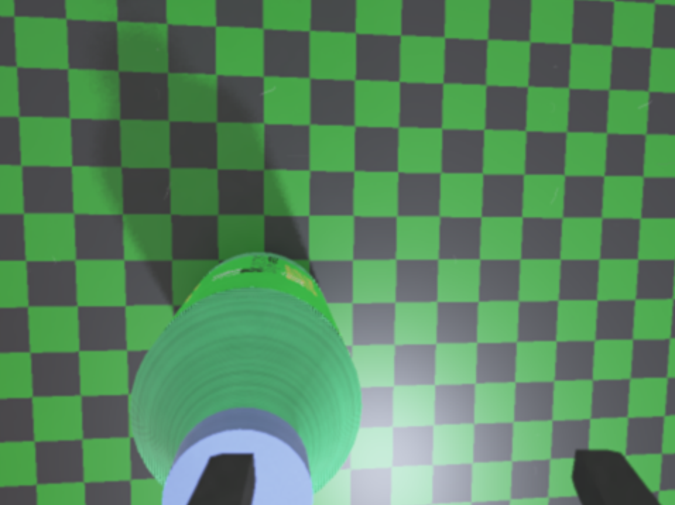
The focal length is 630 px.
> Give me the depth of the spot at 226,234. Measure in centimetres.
29.4 cm
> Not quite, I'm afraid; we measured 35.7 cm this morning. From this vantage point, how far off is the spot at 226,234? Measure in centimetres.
35.7 cm
